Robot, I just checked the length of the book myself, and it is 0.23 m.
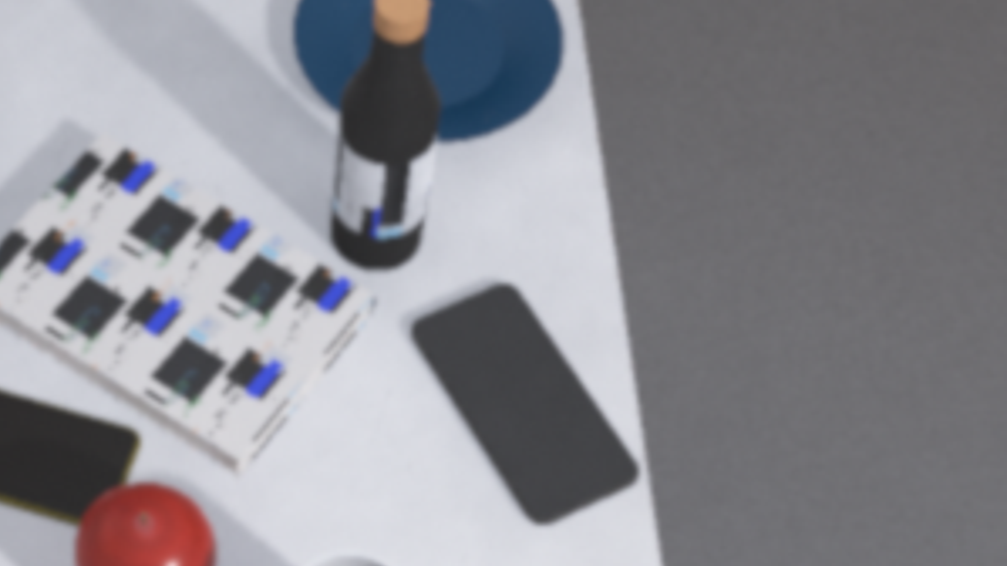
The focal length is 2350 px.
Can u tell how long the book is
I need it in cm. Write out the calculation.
Real size = 23.0 cm, as given
There's nothing to calculate: the length is 23.0 cm.
